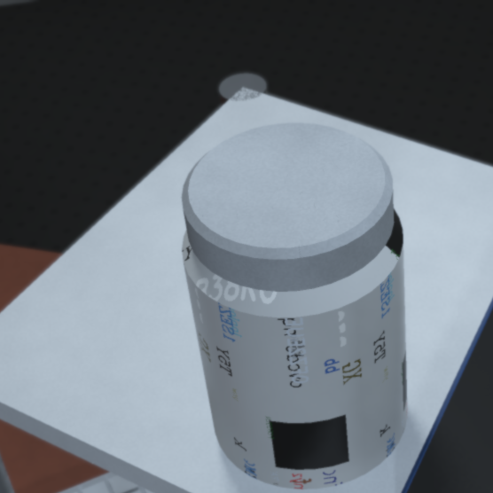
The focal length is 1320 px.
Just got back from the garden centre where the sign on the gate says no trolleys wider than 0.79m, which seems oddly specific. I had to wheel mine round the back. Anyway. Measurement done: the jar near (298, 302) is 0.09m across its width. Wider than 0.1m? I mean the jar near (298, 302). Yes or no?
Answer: No
